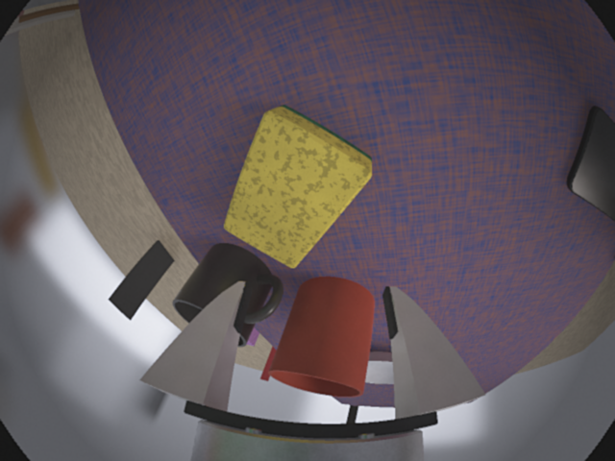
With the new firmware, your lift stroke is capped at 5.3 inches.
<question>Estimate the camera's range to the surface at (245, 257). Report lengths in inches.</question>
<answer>about 8.7 inches</answer>
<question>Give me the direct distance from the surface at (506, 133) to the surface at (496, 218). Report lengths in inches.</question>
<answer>about 2.7 inches</answer>
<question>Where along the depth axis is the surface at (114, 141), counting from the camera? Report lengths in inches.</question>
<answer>about 49 inches</answer>
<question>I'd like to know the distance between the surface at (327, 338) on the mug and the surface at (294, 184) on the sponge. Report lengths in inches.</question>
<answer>about 4.9 inches</answer>
